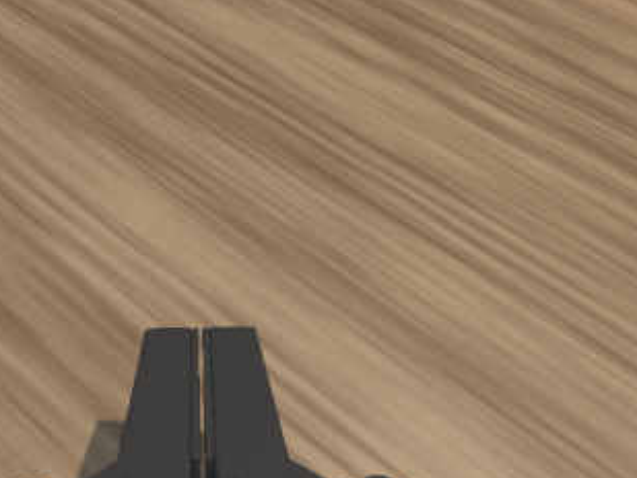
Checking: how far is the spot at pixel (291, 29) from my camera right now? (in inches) 10 inches
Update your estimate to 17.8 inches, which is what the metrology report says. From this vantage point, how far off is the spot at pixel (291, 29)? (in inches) 17.8 inches
